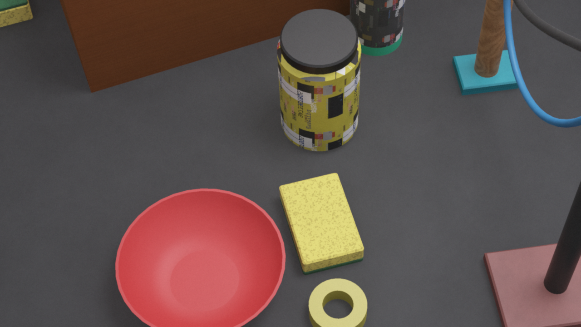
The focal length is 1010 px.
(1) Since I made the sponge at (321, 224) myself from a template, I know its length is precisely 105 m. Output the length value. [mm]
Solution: Roughly 105 mm. The 105 m figure must have the wrong number or unit.
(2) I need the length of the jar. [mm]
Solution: 166 mm.
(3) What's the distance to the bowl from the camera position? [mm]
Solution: 1086 mm.
